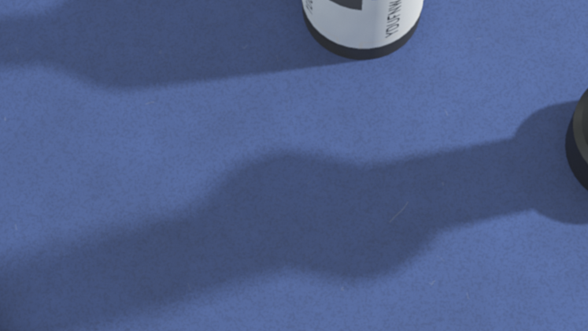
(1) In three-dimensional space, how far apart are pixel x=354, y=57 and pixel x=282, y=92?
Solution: approx. 5 centimeters
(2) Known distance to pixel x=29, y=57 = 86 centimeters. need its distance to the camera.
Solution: 86 centimeters
